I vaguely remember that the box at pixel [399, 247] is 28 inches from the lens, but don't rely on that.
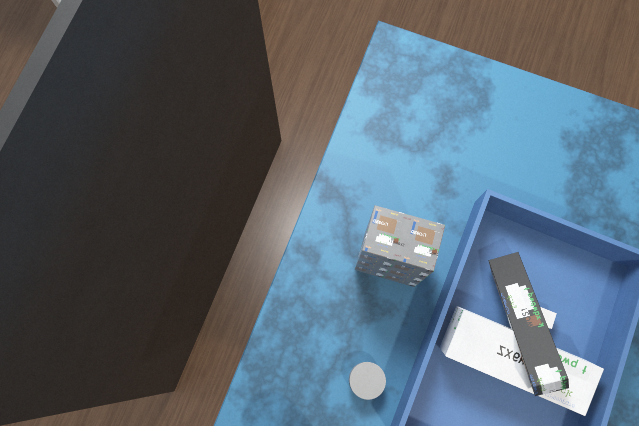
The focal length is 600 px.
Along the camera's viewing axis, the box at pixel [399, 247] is 30.9 inches out.
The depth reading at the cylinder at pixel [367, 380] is 34.5 inches.
